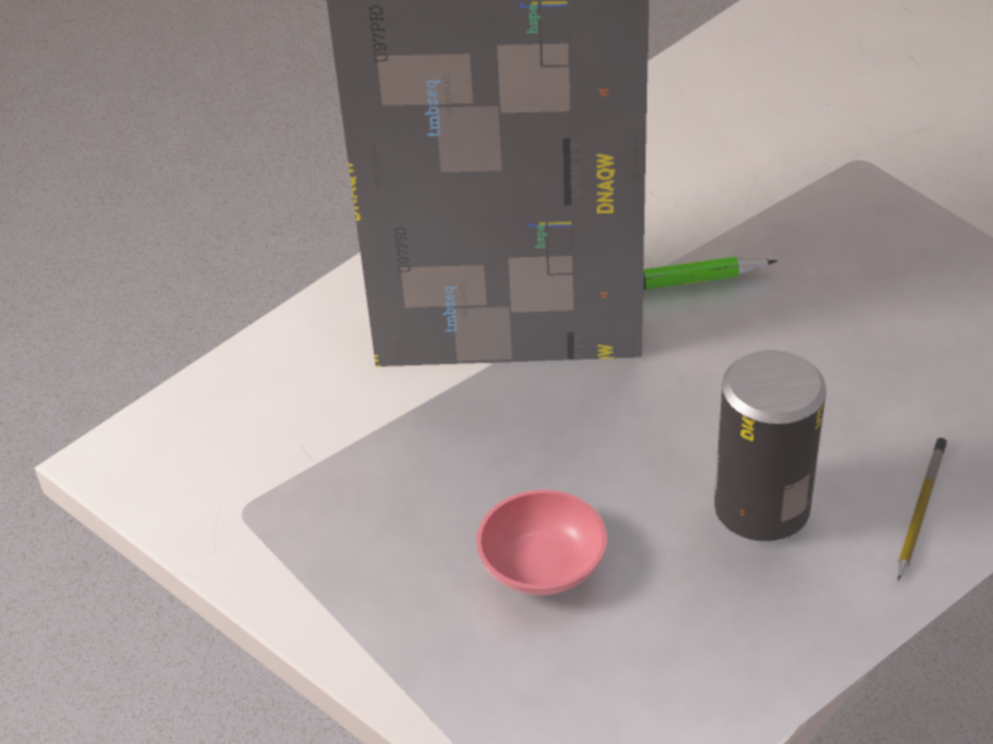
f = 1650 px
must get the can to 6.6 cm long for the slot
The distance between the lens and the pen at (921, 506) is 112.1 cm.
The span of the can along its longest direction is 13.2 cm.
